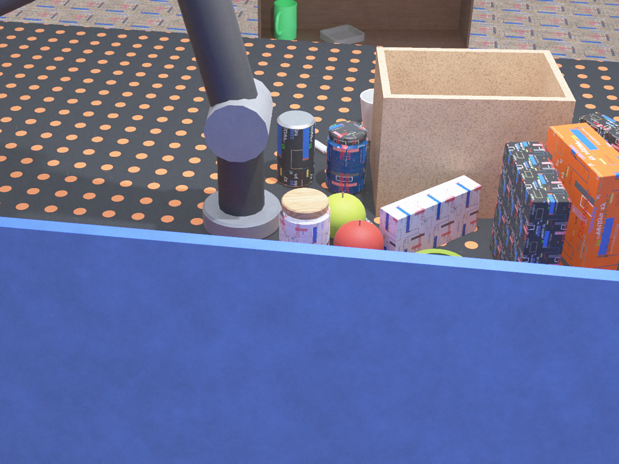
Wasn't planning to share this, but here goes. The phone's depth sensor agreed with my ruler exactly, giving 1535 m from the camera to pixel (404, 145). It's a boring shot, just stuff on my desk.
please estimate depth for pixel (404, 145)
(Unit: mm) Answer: Roughly 1535 mm. The 1535 m figure must have the wrong number or unit.
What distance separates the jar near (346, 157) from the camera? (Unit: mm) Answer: Approximately 1617 mm.
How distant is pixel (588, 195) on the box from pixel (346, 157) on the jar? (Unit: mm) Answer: Approximately 430 mm.
